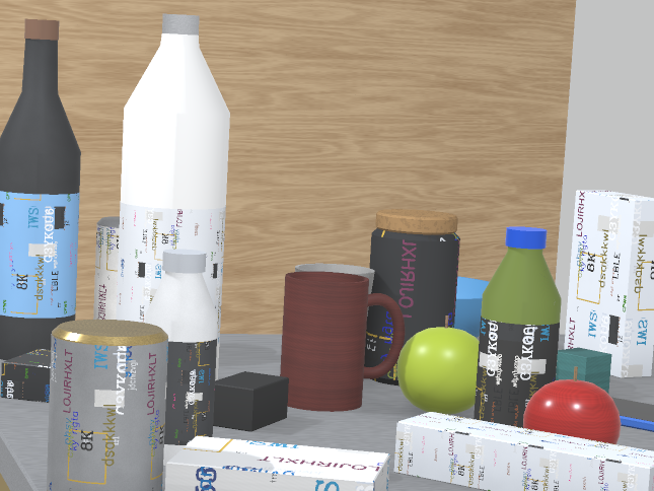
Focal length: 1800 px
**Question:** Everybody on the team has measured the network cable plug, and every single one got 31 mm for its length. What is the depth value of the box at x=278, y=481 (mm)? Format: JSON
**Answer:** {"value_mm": 1118}

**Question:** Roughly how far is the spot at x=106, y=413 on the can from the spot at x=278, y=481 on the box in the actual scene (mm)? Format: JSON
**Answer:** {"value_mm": 115}

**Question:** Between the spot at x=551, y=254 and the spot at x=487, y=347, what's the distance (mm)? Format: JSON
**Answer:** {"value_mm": 5712}

